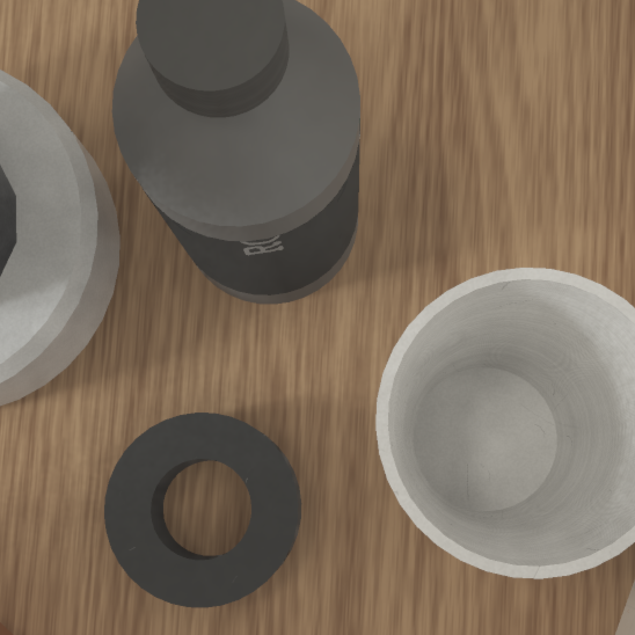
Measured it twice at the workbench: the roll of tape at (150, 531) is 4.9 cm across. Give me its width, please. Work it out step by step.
Physical span = 4.9 cm, as given
There's nothing to calculate: the width is 4.9 cm.
